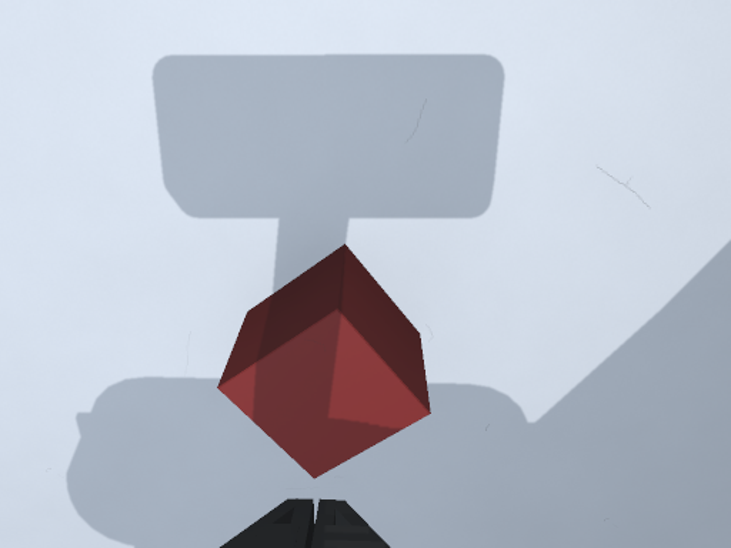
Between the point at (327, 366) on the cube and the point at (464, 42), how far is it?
86 millimeters.
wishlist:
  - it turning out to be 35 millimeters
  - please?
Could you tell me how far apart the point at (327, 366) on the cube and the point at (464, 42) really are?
86 millimeters.
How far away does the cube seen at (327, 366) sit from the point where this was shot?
137 millimeters.
